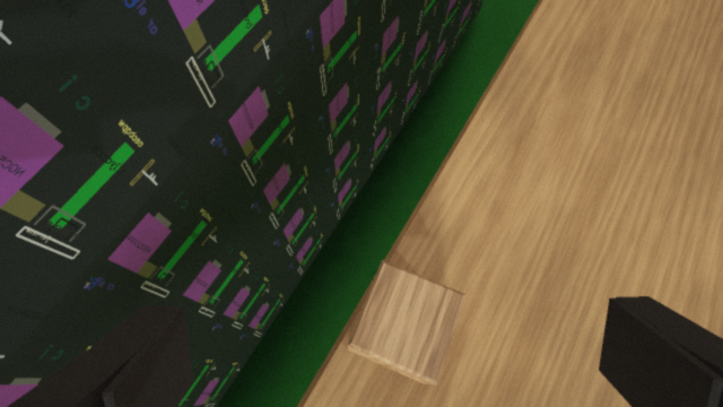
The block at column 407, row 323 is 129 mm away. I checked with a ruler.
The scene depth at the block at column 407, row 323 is 129 mm.
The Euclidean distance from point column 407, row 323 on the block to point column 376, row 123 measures 813 mm.
